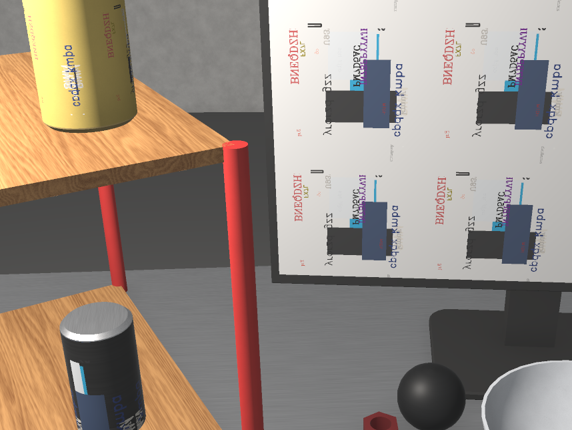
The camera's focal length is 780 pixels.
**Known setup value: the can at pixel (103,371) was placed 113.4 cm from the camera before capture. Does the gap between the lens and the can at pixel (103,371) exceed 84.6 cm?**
Yes.

